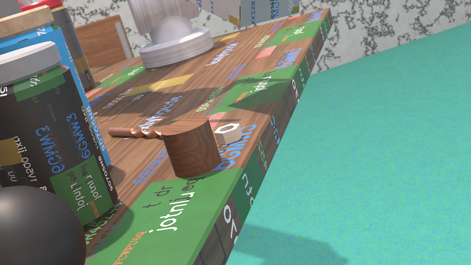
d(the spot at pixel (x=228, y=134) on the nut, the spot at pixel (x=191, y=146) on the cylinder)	0.059 metres.
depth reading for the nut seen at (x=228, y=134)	0.47 metres.
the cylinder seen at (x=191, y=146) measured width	0.036 metres.
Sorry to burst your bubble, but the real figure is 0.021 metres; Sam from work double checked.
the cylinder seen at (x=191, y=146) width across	0.021 metres.
